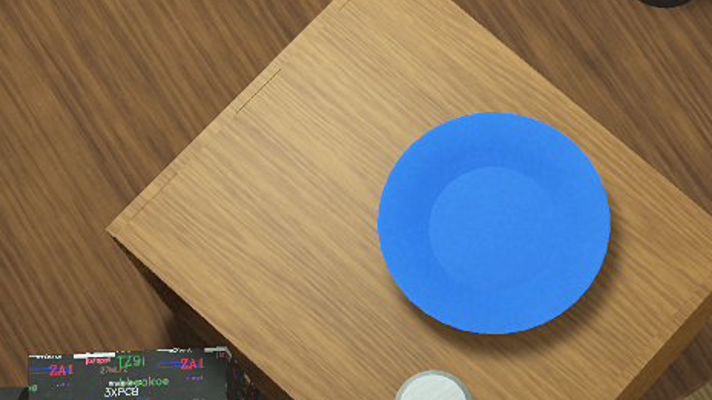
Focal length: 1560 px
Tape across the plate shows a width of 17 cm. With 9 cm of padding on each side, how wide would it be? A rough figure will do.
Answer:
Going by the figure you gave, it's 35 cm.
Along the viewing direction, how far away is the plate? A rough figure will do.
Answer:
117 cm from the camera.
